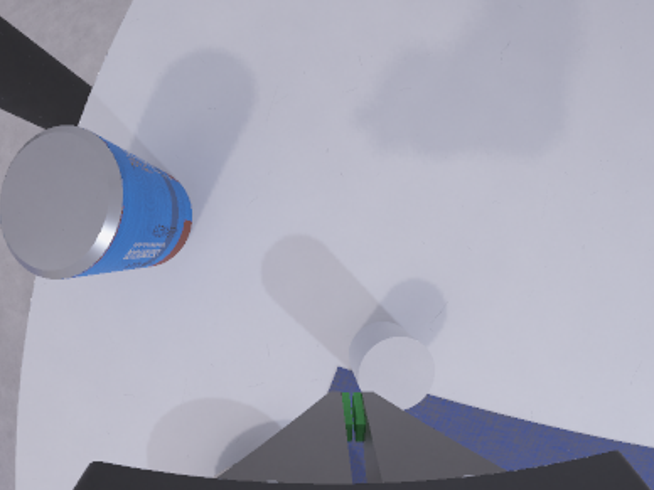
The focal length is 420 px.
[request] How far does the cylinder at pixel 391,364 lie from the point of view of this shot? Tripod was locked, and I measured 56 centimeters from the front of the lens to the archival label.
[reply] ~23 centimeters.
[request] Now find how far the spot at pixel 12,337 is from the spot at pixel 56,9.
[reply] ~114 centimeters.
